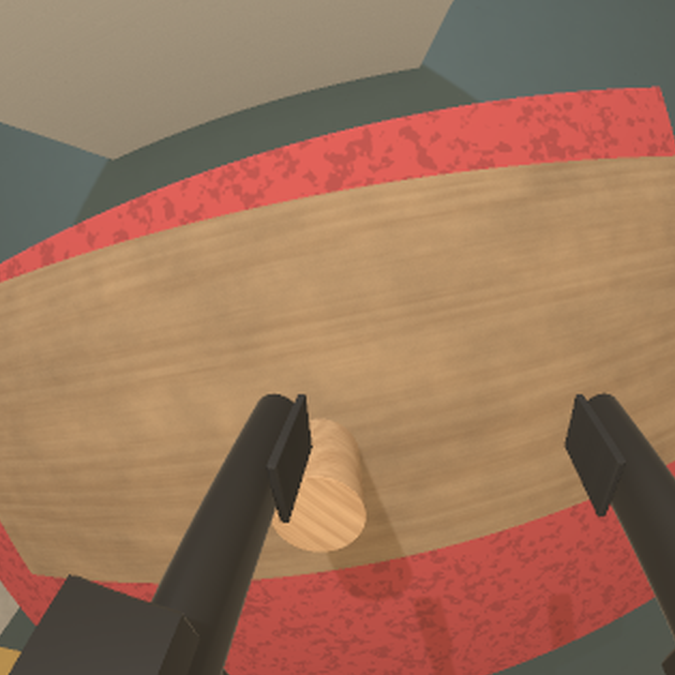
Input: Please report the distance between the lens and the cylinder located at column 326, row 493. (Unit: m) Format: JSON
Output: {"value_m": 0.211}
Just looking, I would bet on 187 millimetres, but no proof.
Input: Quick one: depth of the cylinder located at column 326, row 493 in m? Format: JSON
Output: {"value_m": 0.211}
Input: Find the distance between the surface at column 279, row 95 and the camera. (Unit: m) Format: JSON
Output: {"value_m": 0.868}
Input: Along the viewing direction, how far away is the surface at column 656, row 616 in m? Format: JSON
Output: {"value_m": 1.334}
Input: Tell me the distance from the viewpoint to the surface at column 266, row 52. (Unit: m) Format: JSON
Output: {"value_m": 0.636}
